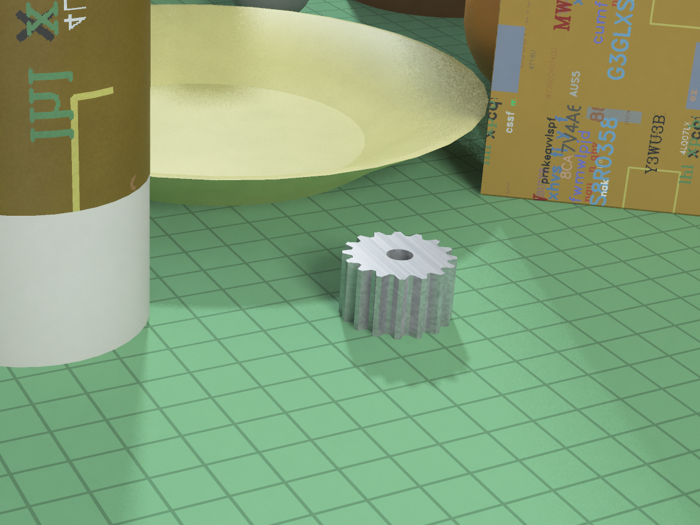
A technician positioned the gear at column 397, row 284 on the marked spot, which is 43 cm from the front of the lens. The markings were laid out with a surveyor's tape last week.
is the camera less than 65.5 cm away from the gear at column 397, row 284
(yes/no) yes
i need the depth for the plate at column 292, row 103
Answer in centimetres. 61.6
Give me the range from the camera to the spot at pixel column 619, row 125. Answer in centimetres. 52.9
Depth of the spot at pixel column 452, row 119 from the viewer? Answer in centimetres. 55.6
